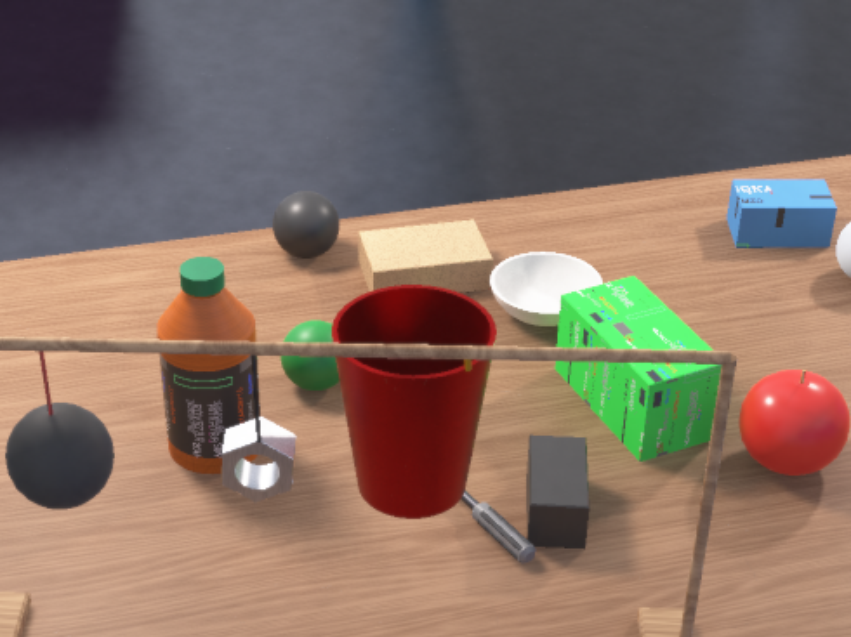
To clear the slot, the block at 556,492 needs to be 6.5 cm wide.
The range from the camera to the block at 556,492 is 110.6 cm.
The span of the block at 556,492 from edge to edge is 4.1 cm.
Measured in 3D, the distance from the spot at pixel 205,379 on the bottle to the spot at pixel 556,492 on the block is 25 cm.
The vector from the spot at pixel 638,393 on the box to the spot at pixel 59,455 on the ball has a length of 46.2 cm.
